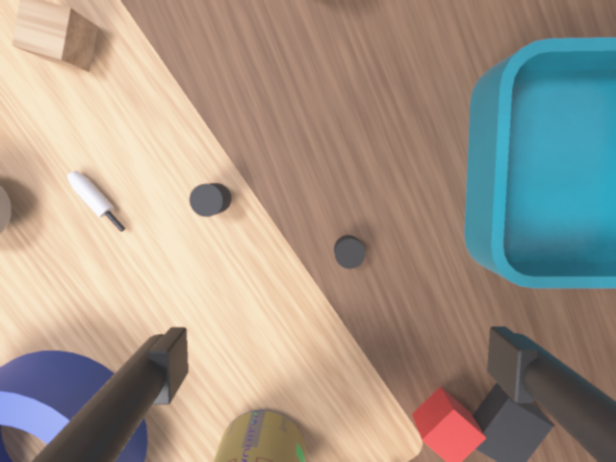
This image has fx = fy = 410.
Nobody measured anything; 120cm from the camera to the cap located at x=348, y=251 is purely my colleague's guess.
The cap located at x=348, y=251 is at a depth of 22.3cm.
